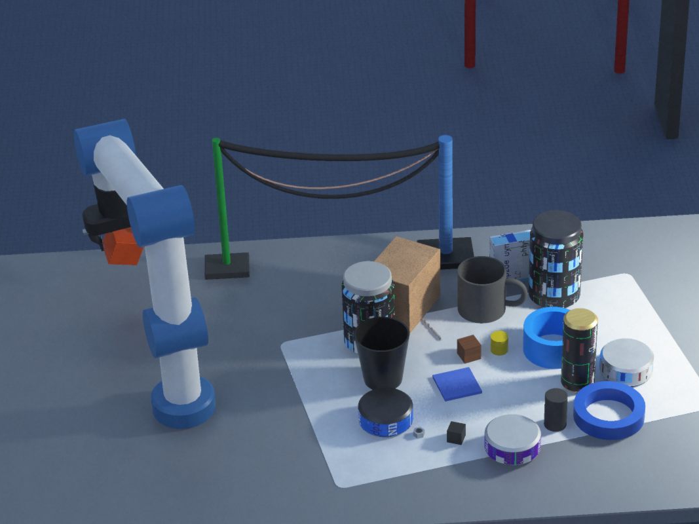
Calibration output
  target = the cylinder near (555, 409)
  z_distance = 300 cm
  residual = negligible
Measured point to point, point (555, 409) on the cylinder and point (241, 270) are 65 cm apart.
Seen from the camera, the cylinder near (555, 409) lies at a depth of 300 cm.
